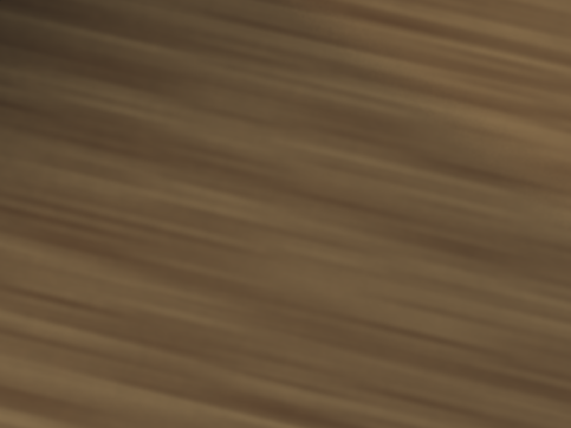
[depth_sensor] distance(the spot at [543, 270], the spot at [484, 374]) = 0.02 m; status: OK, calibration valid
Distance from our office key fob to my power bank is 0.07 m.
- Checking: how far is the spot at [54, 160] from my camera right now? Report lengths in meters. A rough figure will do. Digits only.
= 0.61
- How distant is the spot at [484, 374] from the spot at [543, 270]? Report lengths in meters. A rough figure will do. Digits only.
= 0.02
